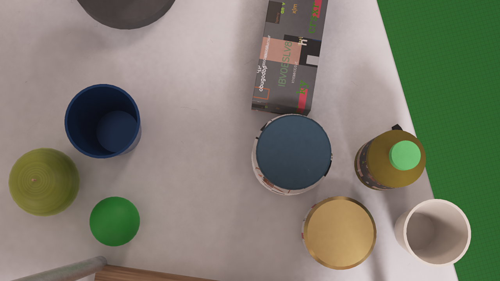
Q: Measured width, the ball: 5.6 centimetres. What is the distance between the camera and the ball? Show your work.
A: True size = 5.6 cm (given)
Edge pixels: (89, 221), (139, 221)
Size in pixels = 139 − 89 = 50 px
Focal length ≈ 680 px
Distance = focal length × true size ÷ size in pixels = 680 × 5.6 ÷ 50 = 76.2 cm
